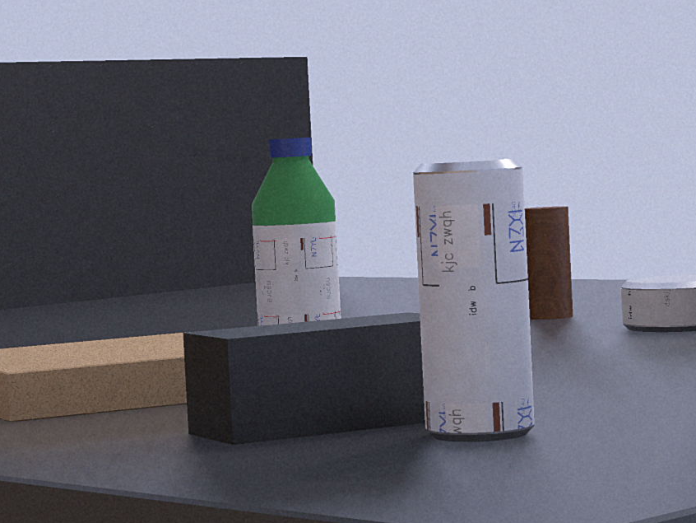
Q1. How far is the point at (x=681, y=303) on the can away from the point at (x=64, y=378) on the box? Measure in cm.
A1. About 51.2 centimeters

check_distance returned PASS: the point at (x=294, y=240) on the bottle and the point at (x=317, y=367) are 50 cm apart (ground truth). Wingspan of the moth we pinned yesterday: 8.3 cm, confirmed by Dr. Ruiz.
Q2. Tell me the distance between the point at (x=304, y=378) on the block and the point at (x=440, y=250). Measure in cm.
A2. About 11.3 centimeters

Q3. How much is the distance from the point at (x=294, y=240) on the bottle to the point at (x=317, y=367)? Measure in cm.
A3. 50 centimeters

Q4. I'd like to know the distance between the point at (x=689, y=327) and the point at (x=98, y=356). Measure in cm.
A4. About 50.2 centimeters

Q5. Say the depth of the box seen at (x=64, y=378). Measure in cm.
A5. About 136.3 centimeters

